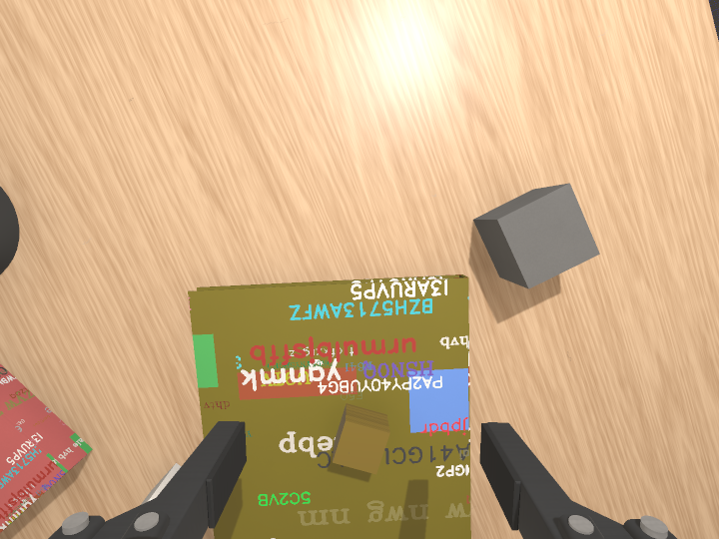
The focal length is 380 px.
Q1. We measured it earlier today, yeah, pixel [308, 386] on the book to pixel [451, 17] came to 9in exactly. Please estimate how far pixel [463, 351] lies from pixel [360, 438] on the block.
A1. 3in.

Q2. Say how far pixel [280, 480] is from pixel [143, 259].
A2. 6in.

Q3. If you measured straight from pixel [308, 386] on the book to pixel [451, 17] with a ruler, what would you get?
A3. 9in.

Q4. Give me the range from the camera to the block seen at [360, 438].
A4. 8in.

